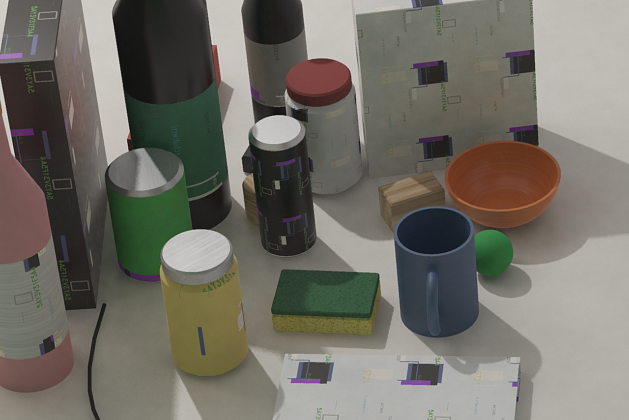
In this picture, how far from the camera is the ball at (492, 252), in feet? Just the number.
8.5
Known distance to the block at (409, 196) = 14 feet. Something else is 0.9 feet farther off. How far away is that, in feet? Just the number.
14.9
